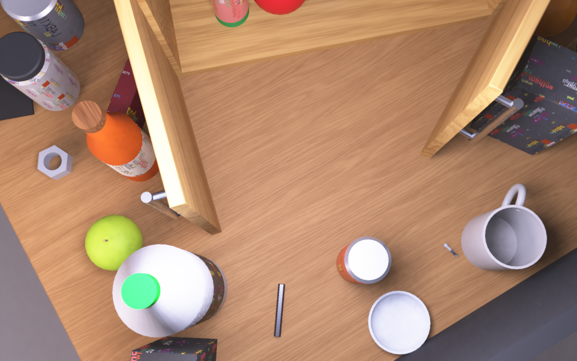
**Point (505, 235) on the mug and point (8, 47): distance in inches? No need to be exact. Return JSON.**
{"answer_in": 26}

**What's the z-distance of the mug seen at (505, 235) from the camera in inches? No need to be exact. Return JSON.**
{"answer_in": 33}

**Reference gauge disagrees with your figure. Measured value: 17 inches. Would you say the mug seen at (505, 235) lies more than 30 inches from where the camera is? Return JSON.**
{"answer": false}

